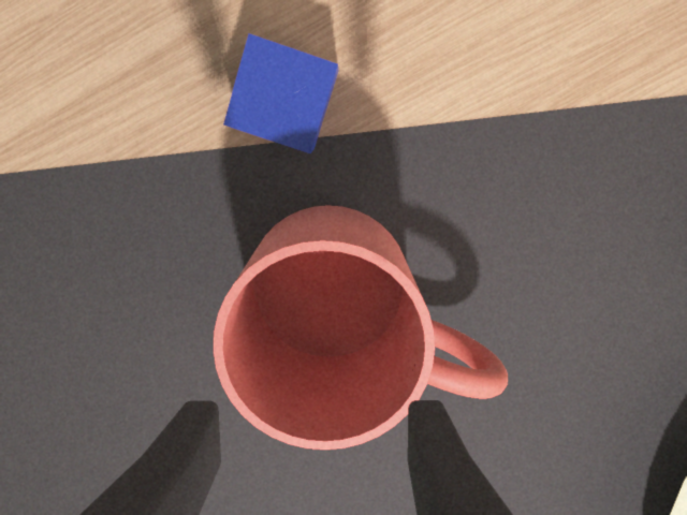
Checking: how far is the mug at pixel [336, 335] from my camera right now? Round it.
Roughly 27 cm.
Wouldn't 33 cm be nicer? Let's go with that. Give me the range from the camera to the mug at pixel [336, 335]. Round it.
Roughly 27 cm.
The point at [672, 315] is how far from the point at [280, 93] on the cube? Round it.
Roughly 20 cm.
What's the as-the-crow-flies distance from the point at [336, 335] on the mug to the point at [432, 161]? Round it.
Roughly 9 cm.
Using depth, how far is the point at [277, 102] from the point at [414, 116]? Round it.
Roughly 6 cm.
